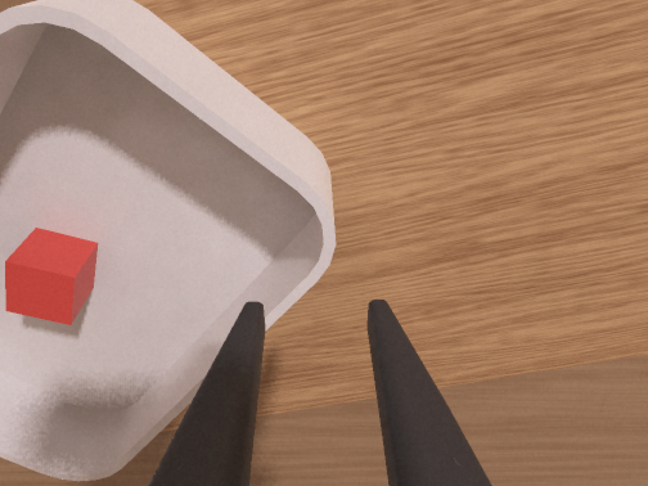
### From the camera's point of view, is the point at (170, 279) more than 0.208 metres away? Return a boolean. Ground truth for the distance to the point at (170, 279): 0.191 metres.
False

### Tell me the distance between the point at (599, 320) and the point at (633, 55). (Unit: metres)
About 0.107 metres

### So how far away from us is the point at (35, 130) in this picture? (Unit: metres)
About 0.159 metres

